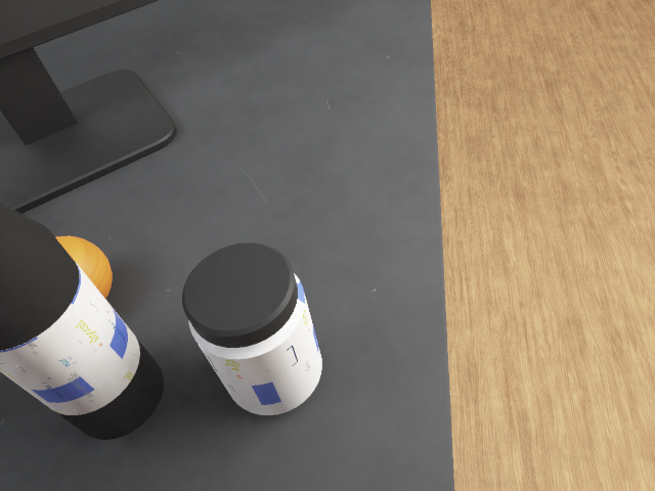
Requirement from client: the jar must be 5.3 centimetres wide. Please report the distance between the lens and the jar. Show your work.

Physical span ≈ 5.7 cm
Opposite edges: (205, 354), (306, 304)
Span in the image = sqrt((306 - 205)^2 + (354 - 304)^2) = 113 px
Focal length ≈ 510 px
Depth = focal length * physical span / span in the image = 510 * 5.7 / 113 = 25.7 cm
